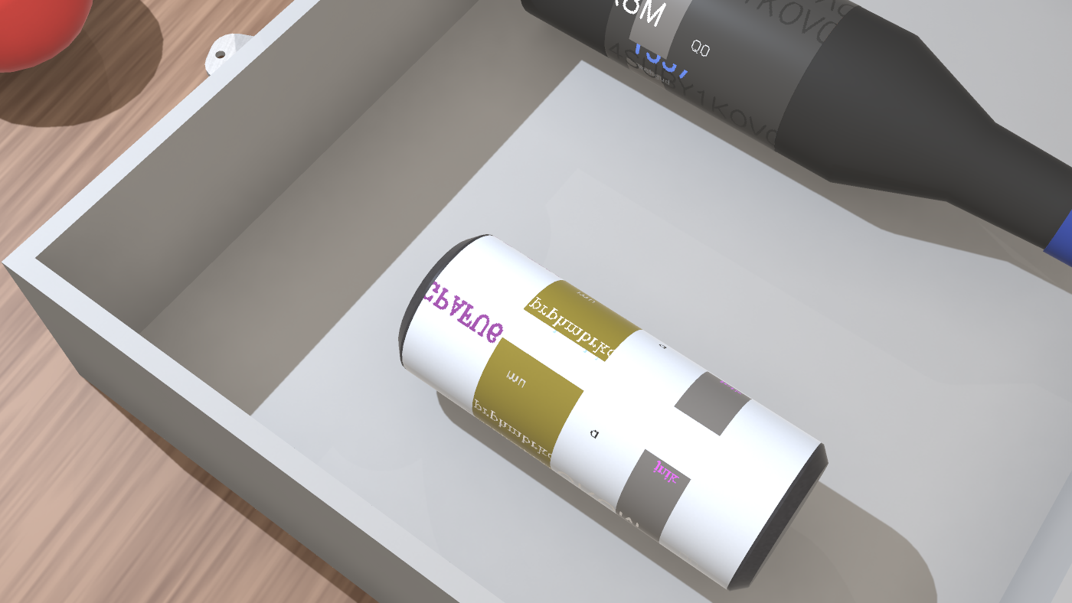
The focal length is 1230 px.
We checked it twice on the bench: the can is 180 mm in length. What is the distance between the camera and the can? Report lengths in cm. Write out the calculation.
Physical size = 18.0 cm (as stated)
Endpoints: (420, 284), (789, 526)
Size in the image = √((789 − 420)² + (526 − 284)²) = 441 px
Distance = focal length × physical size / size in the image = 1230 × 18.0 / 441 = 50.2 cm
